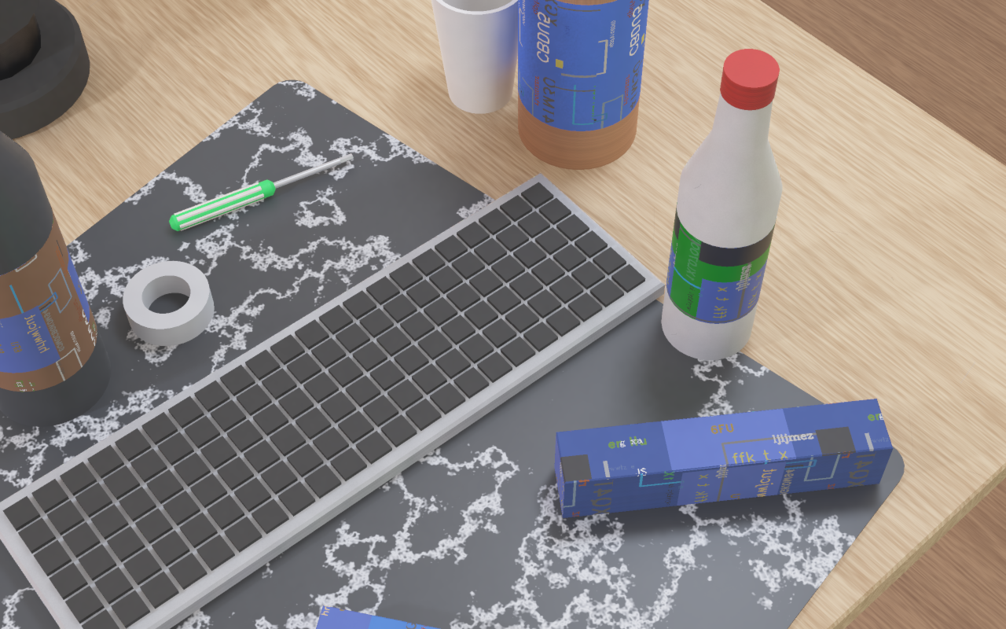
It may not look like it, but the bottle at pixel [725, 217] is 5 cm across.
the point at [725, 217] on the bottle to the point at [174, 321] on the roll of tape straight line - 31 cm
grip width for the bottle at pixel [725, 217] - 5 cm
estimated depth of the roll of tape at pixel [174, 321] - 82 cm
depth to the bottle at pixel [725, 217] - 72 cm
